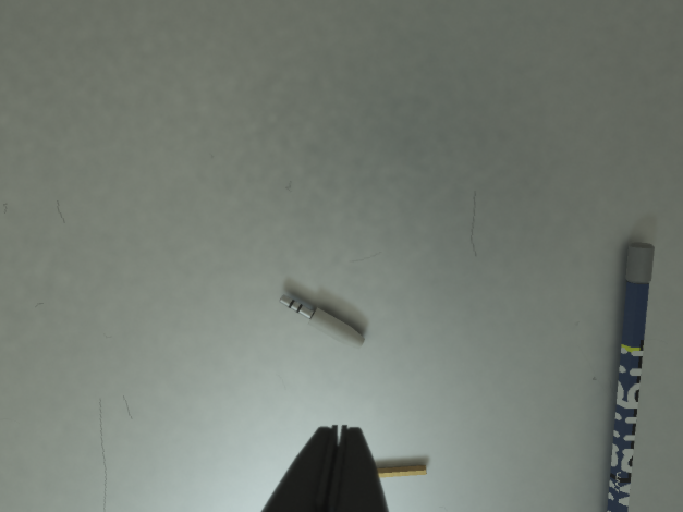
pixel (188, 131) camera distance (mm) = 179
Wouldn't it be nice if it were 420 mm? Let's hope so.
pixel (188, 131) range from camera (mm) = 179
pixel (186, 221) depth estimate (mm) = 185
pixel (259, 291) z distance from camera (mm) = 188
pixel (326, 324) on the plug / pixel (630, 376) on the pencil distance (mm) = 118
